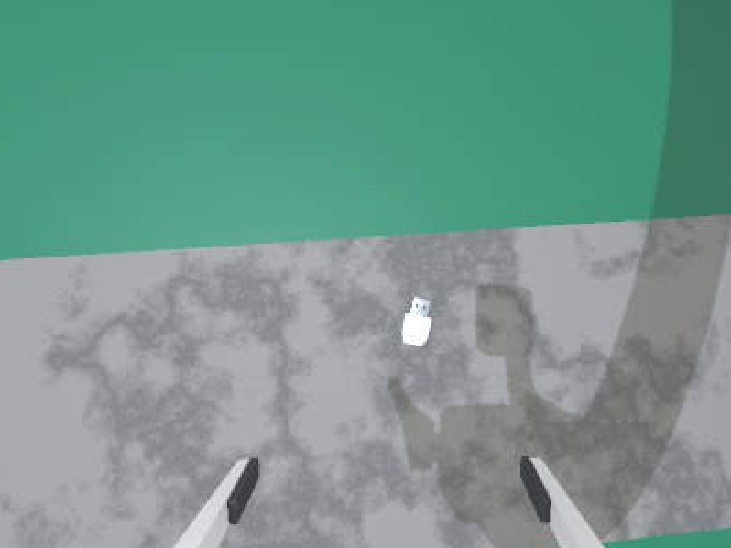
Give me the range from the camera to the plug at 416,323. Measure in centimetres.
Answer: 30.3
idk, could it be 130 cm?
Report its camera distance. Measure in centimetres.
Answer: 30.3
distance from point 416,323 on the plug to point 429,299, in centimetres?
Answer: 2.2
